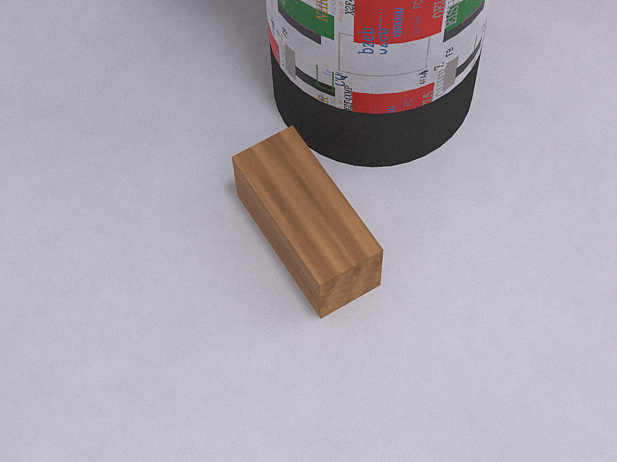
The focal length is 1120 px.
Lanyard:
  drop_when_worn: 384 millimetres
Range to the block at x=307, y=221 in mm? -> 426 mm
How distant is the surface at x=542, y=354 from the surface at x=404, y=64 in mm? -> 123 mm
